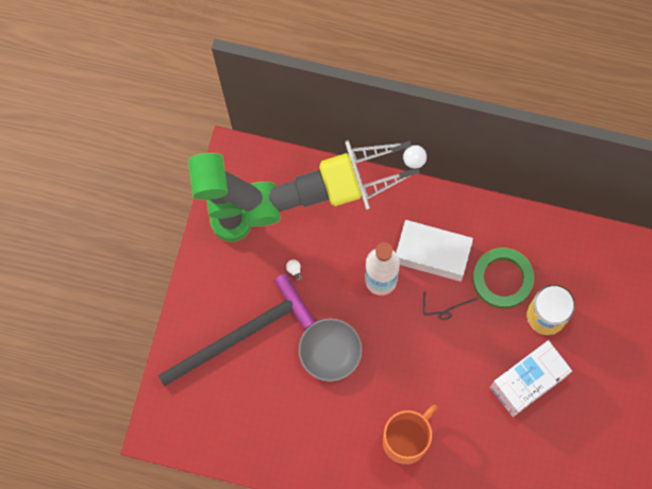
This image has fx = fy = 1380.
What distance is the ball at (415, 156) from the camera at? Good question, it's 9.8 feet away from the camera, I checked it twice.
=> Based on your figure, 9.8 feet.
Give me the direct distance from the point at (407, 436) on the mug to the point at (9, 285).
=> I get 5 feet.
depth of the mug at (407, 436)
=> 10.4 feet.
